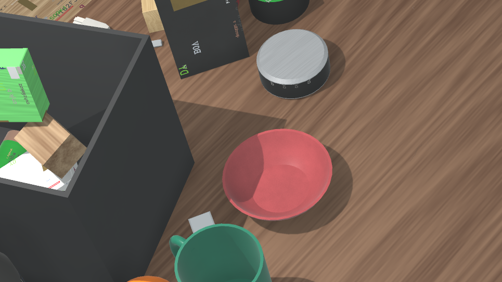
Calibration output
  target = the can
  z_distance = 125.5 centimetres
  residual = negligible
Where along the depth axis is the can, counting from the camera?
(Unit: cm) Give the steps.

Depth = 125.5 cm, as given
Answer: 125.5 cm
